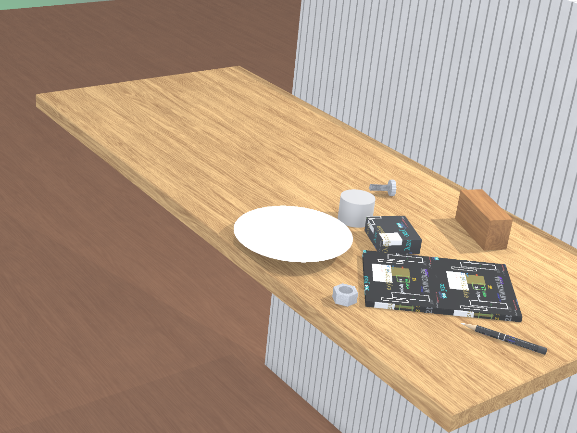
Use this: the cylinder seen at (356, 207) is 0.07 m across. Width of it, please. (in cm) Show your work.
Real size ≈ 7.0 cm (from the question)
No estimate is needed, so the answer is 7.0 cm.
